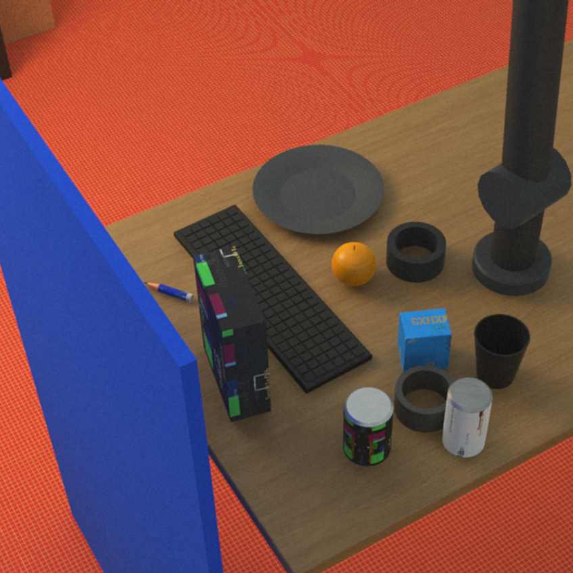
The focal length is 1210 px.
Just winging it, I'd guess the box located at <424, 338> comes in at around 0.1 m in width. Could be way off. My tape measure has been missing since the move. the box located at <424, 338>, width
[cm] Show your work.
Distance: about 192.5 cm
Opposite edges: (398, 342), (451, 337)
Size in pixels = sqrt((451 - 398)^2 + (342 - 337)^2) = 53 px
Real size = distance * size in pixels / focal length = 192.5 * 53 / 1210 = 8.4 cm
